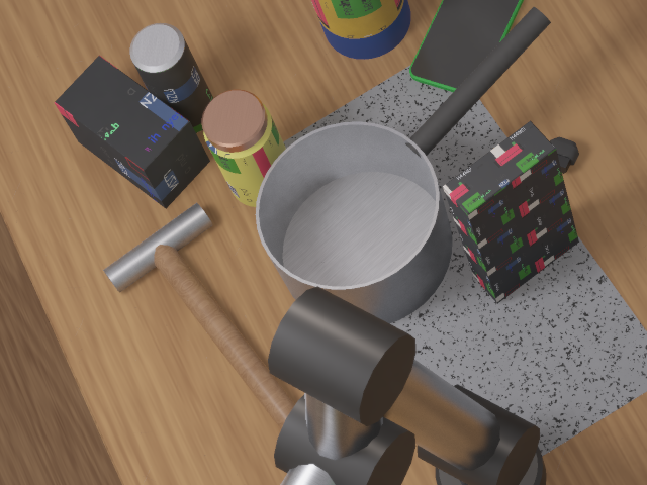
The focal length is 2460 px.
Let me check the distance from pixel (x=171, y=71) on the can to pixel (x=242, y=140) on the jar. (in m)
about 0.11 m
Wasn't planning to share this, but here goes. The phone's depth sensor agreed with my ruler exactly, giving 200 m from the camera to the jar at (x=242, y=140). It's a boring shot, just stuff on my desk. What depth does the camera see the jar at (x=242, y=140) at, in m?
It looks closer to 2.25 m, so I'd double-check that 200 m.
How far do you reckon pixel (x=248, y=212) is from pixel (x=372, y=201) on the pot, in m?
about 0.12 m
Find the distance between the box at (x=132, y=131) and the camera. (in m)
about 2.33 m
